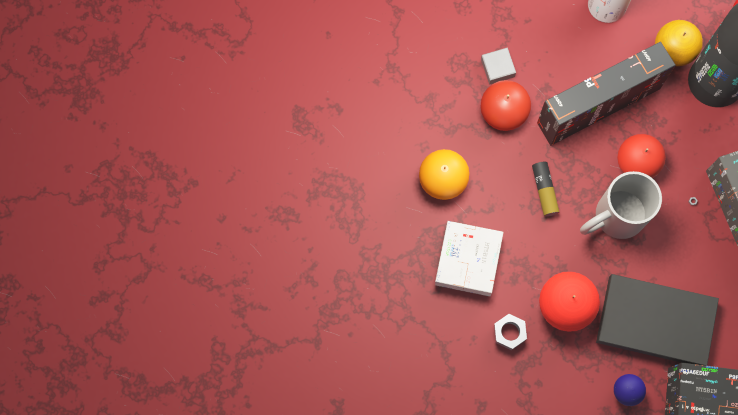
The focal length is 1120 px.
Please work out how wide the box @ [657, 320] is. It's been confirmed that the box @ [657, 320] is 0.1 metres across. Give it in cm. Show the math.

Actual size = 10.0 cm (as stated)
Answer: 10.0 cm
